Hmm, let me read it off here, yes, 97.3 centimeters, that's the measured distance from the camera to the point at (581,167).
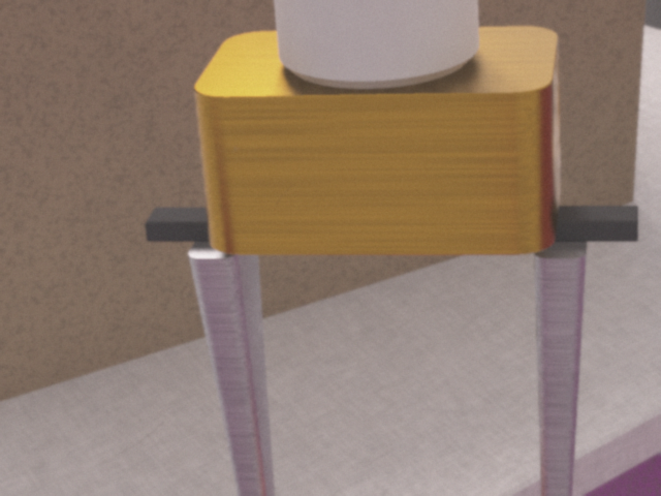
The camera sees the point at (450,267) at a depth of 96.3 centimeters.
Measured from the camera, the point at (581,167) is 97.3 centimeters away.
